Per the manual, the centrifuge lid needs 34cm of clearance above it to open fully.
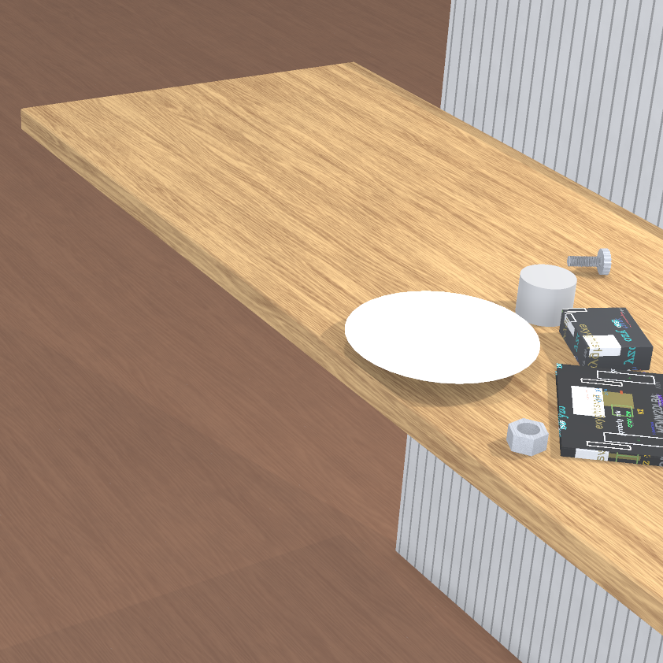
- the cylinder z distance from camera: 163cm
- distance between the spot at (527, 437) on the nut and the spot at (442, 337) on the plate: 21cm
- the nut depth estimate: 142cm
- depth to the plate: 160cm
